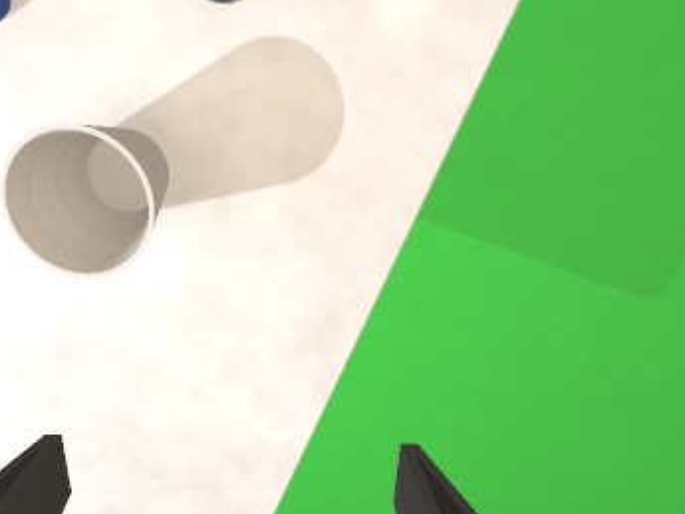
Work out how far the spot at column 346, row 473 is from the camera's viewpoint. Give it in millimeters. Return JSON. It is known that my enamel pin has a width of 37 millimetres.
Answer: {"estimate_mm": 1621}
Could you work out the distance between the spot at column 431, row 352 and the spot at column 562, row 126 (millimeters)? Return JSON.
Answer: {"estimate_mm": 625}
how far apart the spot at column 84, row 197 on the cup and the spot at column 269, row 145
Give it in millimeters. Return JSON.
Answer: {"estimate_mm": 129}
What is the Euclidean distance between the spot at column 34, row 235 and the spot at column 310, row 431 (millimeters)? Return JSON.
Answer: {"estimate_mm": 268}
